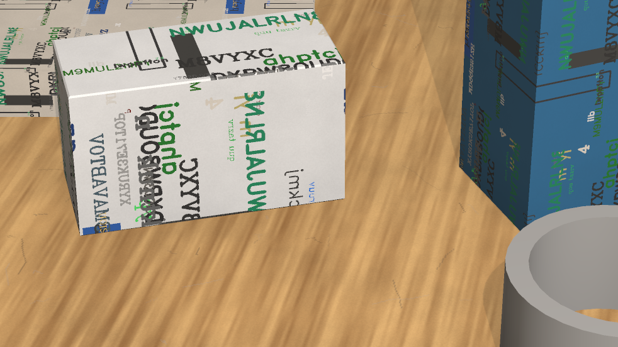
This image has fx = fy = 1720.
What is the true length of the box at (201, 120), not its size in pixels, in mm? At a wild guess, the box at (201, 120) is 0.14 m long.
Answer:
It comes to about 136 millimeters.
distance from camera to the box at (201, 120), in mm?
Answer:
About 799 millimeters.
